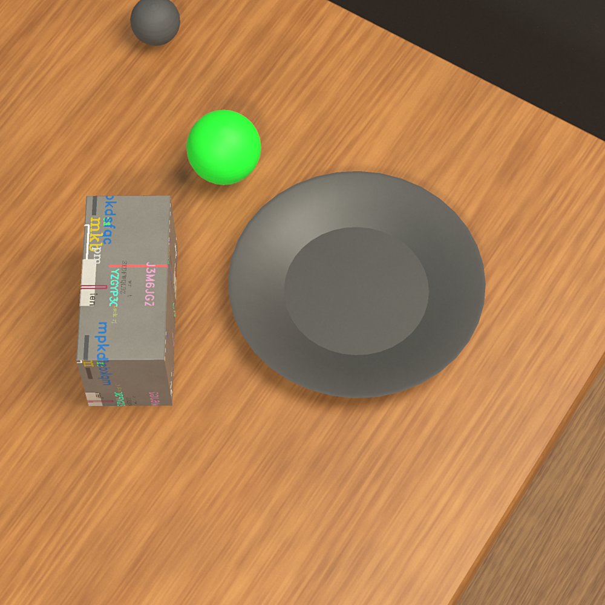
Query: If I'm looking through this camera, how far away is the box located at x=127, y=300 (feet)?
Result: 4 ft
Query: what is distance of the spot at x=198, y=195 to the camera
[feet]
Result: 4.5 ft
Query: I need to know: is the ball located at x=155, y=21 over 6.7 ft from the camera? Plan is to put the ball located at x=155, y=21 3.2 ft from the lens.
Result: no
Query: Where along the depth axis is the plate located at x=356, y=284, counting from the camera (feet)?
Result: 4.3 ft
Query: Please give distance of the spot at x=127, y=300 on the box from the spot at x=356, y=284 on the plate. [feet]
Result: 0.6 ft
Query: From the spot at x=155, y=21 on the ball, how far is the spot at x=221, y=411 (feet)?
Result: 1.1 ft
